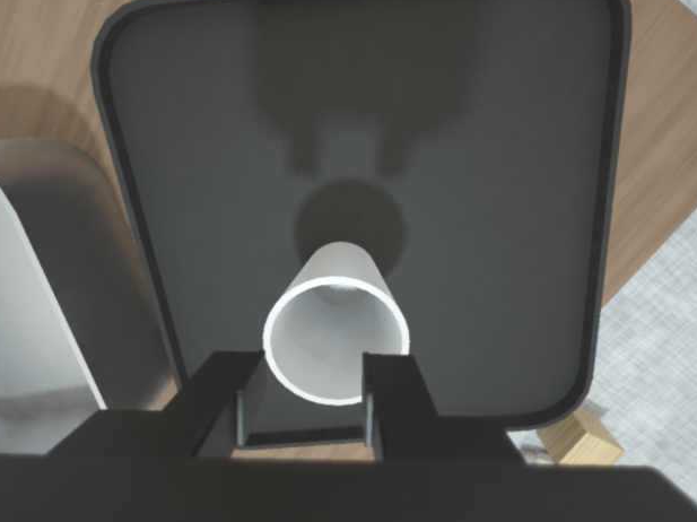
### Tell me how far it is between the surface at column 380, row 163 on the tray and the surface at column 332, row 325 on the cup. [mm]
~102 mm.

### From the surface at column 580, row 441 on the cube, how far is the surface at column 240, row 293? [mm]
~247 mm.

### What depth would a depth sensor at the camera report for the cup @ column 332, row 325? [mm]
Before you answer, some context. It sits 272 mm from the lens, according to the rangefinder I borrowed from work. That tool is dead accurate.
272 mm.

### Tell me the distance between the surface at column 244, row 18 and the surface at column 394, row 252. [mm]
~173 mm.

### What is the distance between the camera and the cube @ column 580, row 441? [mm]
~298 mm.

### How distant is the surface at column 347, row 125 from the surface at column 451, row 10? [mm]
~88 mm.

